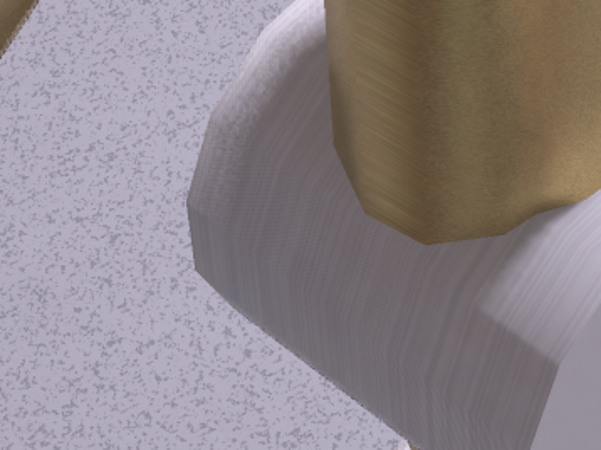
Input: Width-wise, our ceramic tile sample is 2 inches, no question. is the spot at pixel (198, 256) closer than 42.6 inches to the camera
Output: Yes
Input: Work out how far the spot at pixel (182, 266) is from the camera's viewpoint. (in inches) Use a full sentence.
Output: The camera sees the spot at pixel (182, 266) at a depth of 37.6 inches.
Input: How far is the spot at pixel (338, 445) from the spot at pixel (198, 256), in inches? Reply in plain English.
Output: Straight-line distance, the spot at pixel (338, 445) to the spot at pixel (198, 256): 7.2 inches.
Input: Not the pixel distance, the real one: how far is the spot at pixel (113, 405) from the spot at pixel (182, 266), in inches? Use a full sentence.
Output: The straight-line distance between the spot at pixel (113, 405) and the spot at pixel (182, 266) is 2 inches.
